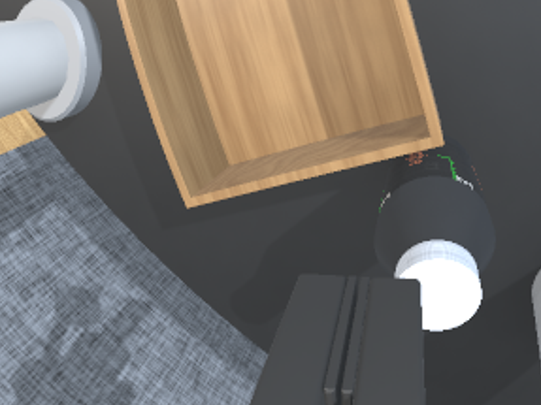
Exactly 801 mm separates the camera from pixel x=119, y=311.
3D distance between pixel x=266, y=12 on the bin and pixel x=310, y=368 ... 266 mm.
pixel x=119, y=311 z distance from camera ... 801 mm.
